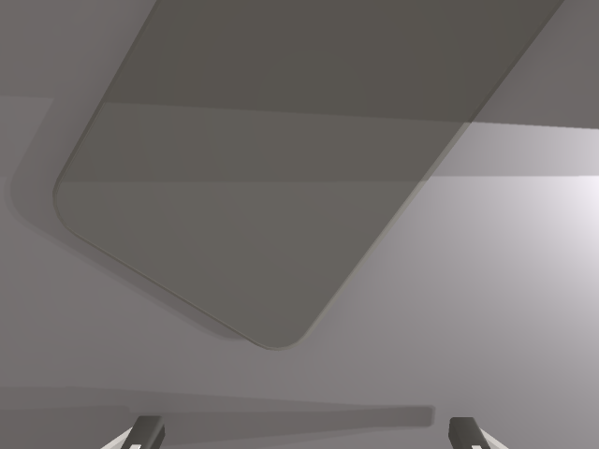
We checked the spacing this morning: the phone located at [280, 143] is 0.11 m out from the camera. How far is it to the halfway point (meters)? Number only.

0.055

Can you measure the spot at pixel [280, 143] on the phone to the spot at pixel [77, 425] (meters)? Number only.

0.109

